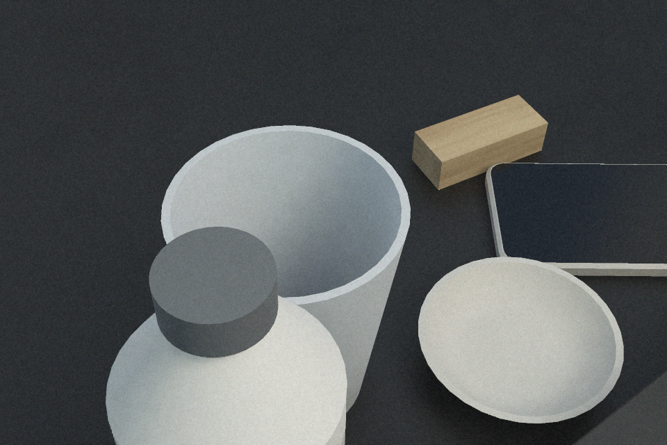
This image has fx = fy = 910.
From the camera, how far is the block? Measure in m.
roughly 0.449 metres
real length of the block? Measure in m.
roughly 0.068 metres
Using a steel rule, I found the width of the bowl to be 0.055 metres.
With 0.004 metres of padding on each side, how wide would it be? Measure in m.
0.063 metres
